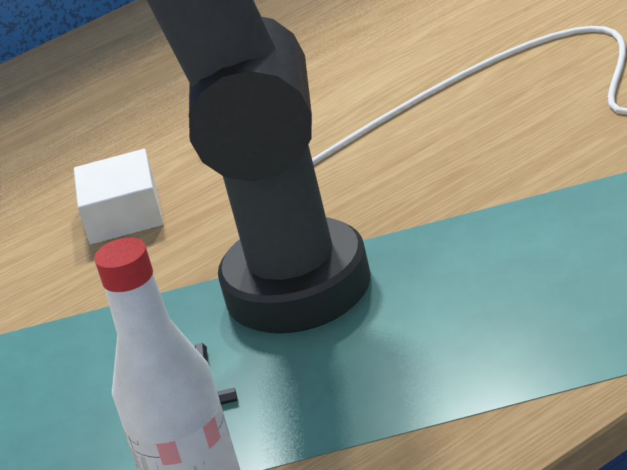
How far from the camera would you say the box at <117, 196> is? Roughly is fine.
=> about 142cm
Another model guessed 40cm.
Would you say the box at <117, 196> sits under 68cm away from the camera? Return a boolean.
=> false
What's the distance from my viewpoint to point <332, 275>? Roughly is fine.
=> about 126cm
